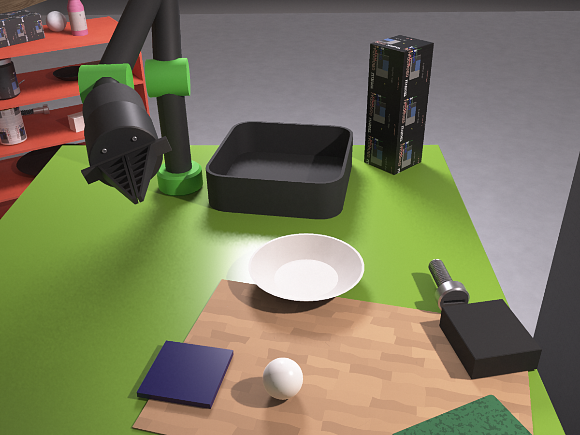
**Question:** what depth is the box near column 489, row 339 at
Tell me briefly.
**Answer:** Around 647 millimeters.

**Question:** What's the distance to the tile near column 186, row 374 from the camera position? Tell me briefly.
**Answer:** 640 millimeters, roughly.

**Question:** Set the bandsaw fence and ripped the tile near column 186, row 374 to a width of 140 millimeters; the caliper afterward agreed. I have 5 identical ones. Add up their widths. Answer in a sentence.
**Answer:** Going by the figure you gave, it's 700 millimeters.

